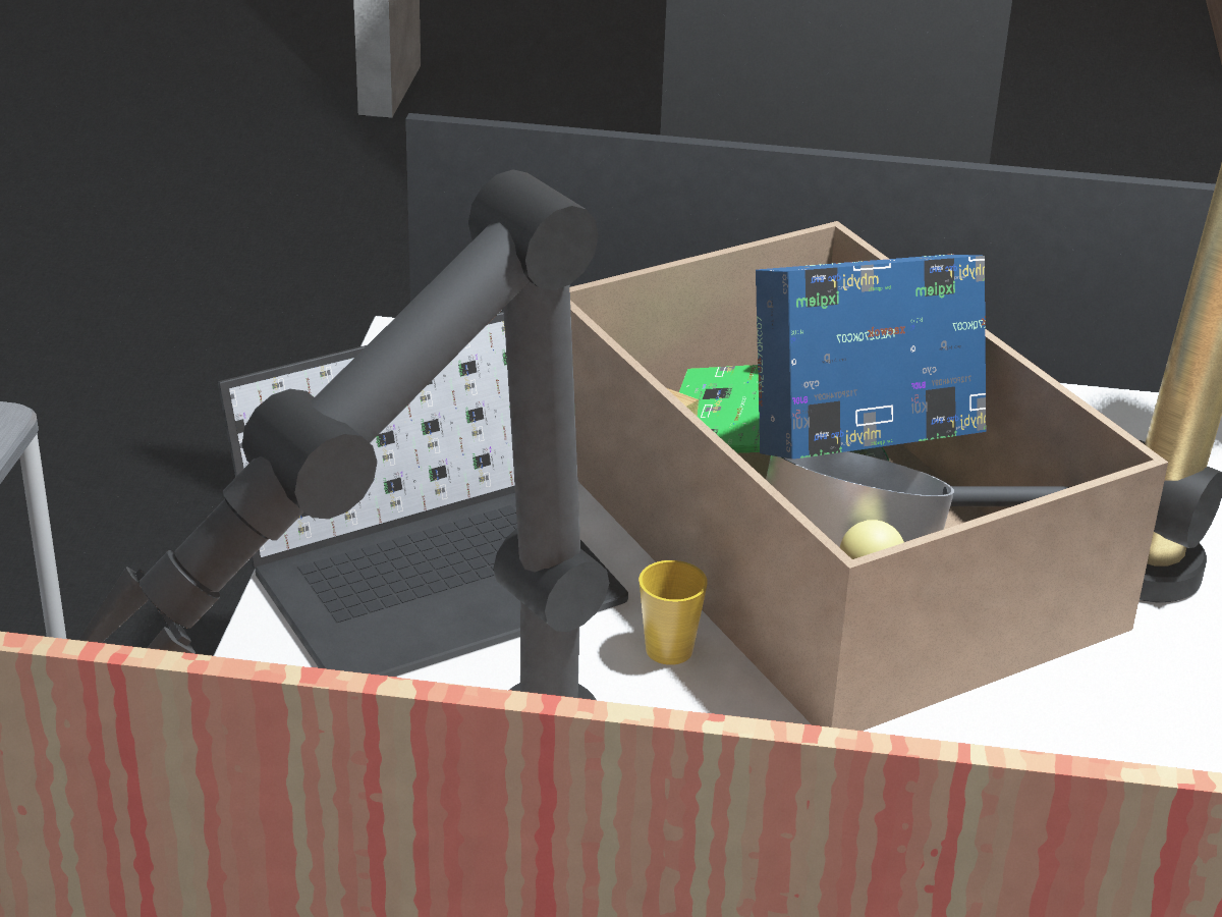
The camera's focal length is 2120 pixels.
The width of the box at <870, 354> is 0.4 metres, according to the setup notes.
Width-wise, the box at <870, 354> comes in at 0.4 metres.
